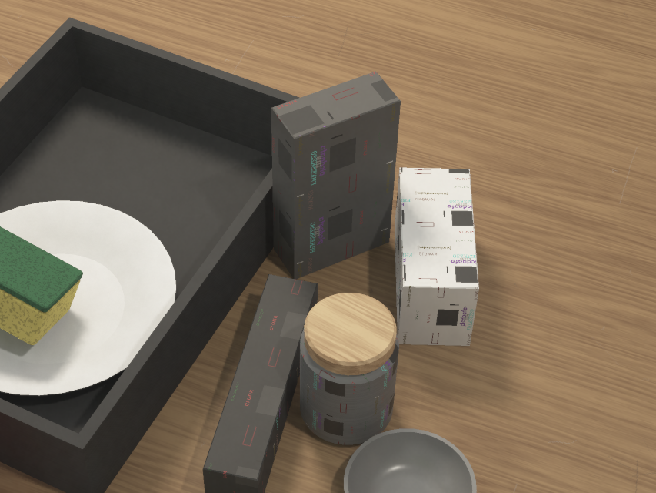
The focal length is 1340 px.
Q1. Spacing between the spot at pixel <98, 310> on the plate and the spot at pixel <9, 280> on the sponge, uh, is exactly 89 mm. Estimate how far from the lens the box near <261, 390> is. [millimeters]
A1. 984 mm

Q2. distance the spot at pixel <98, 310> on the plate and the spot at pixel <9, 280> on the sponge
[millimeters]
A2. 89 mm

